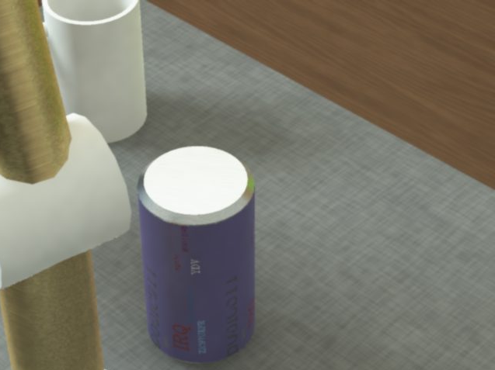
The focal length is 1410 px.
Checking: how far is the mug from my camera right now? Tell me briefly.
It's roughly 37.8 in from the lens.
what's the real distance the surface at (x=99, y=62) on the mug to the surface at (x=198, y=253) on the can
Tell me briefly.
About 8.9 in, straight-line.
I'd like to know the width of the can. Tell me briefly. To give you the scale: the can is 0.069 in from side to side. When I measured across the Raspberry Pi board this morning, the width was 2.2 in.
0.069 in can't be right. It looks like about 2.5 in.
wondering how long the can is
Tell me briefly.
It's 5.2 in long.
